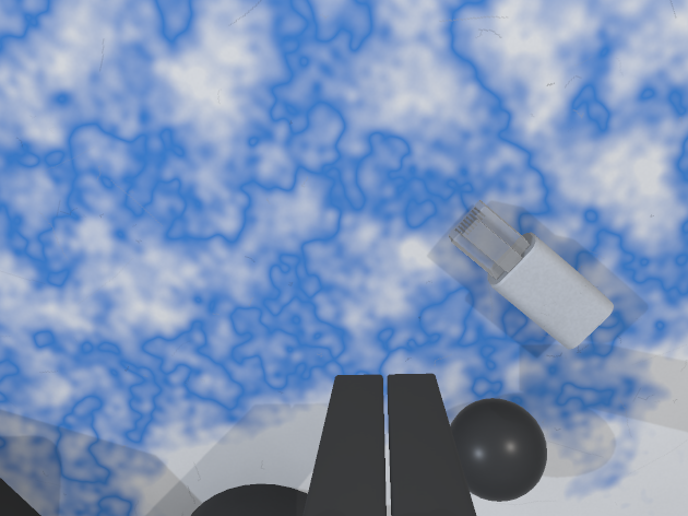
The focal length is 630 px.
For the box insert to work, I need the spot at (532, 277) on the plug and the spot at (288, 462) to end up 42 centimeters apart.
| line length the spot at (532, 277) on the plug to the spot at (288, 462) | 8.7 centimeters |
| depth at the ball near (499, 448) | 15.1 centimeters |
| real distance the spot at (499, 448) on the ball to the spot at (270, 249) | 7.4 centimeters |
